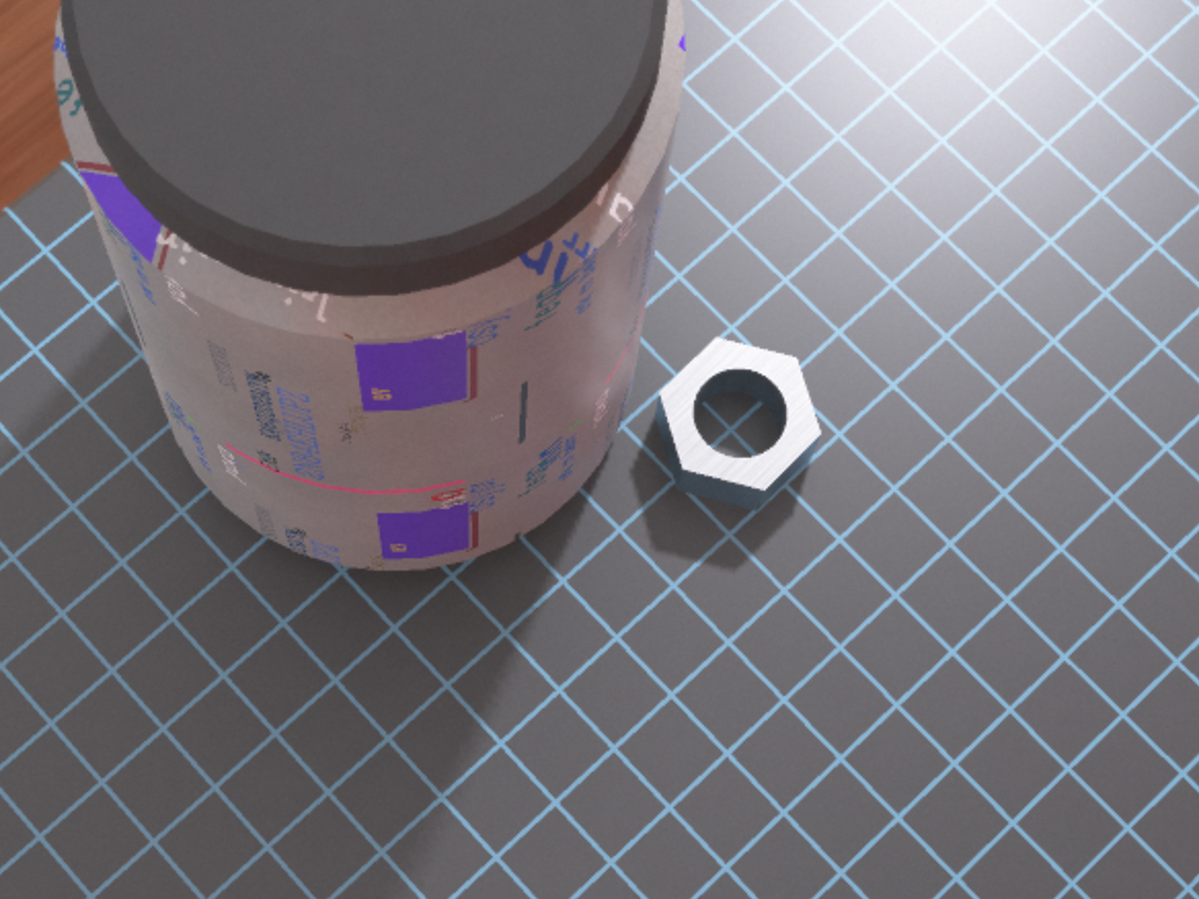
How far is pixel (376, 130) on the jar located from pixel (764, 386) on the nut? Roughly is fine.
15 centimetres
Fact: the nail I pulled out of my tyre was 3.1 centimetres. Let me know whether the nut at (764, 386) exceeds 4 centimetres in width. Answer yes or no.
No
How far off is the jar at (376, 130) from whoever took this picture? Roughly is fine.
35 centimetres
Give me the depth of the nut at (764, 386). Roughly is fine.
48 centimetres
